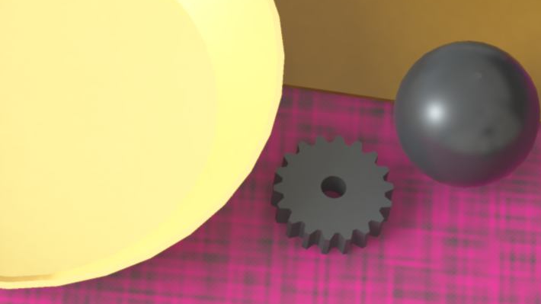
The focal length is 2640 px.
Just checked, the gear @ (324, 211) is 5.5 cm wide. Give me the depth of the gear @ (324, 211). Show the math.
Actual size ≈ 5.5 cm (as stated)
Edges: (274, 176), (388, 213)
Size in the image = √((388 - 274)² + (213 - 176)²) = 120 px
Depth = focal length · actual size / size in the image = 2640 · 5.5 / 120 = 121.0 cm
